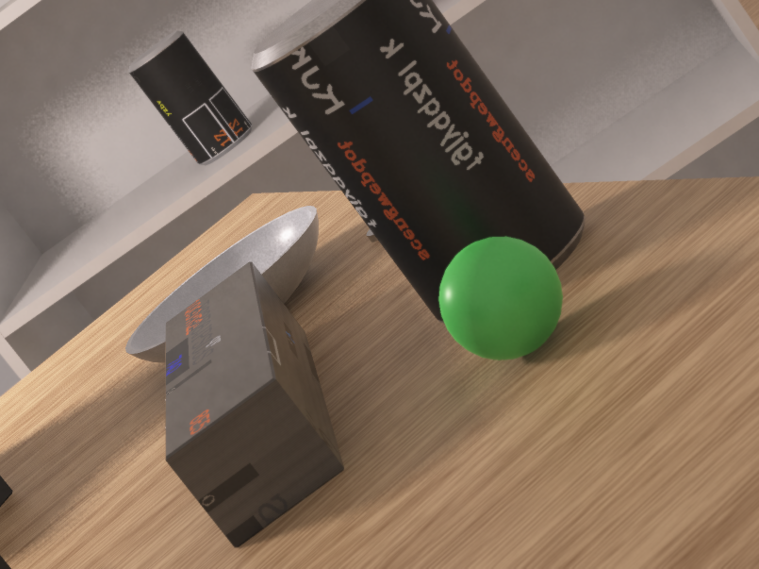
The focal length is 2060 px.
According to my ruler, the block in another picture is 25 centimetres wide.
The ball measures 4 centimetres across.
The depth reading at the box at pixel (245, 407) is 67 centimetres.
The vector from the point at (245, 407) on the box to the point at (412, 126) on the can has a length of 11 centimetres.
